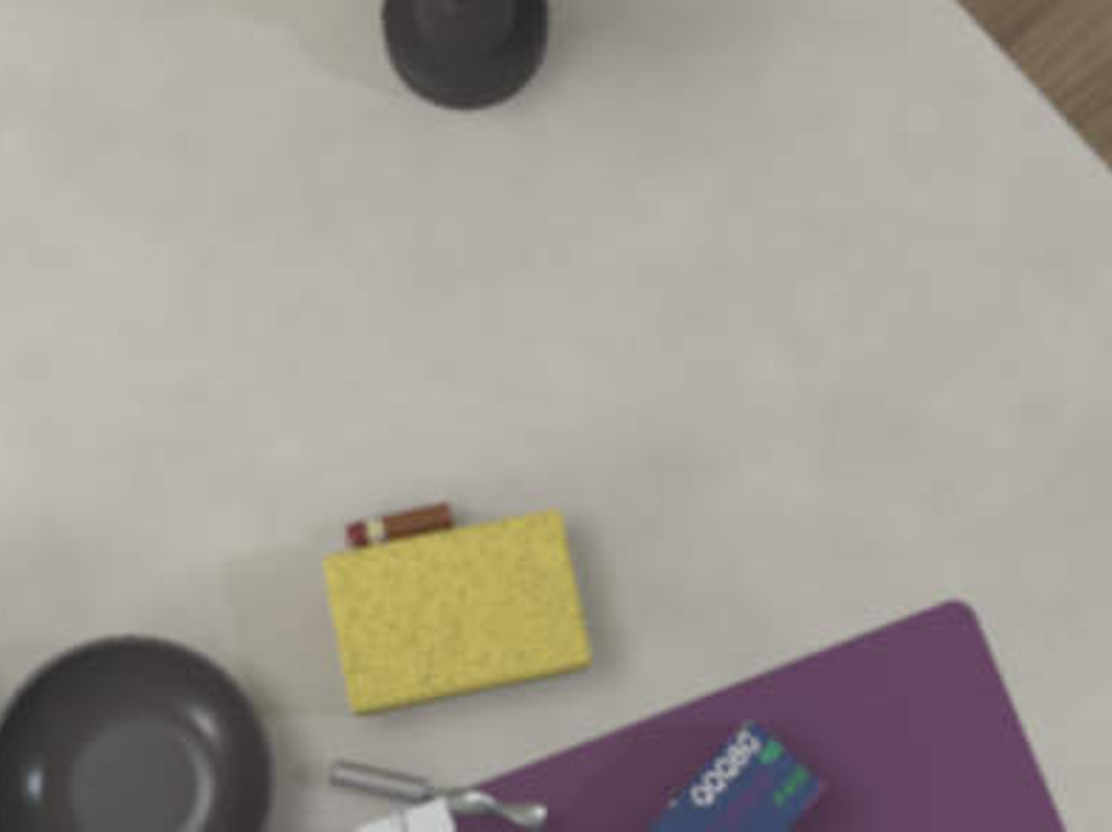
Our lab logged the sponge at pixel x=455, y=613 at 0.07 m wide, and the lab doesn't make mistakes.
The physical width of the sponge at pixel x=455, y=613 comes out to 0.07 m.
